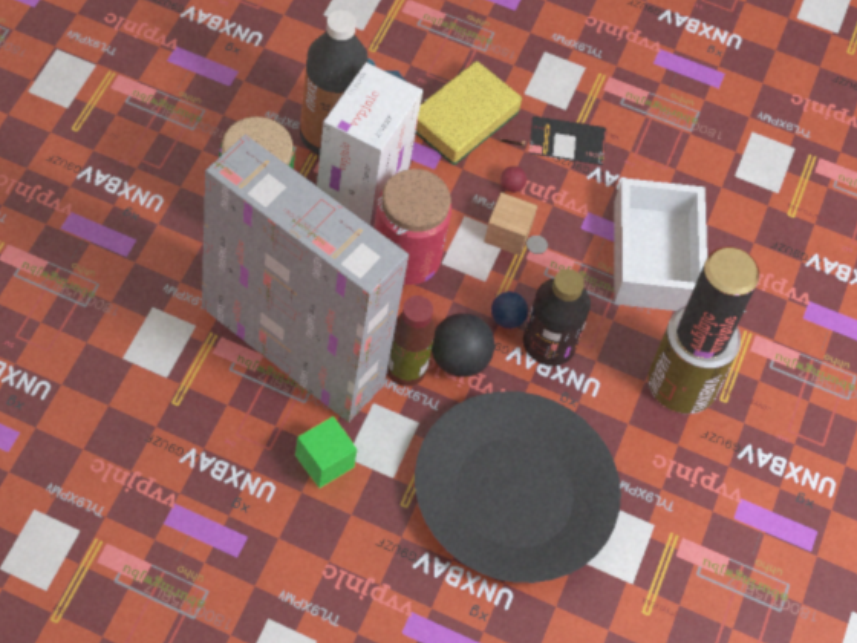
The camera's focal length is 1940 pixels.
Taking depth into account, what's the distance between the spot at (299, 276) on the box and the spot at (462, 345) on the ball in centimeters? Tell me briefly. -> Around 23 cm.
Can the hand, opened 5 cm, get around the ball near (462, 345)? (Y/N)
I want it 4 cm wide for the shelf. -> N
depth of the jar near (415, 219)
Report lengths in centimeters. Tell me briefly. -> I'd estimate 200 cm.
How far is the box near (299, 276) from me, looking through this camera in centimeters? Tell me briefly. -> The depth is 186 cm.
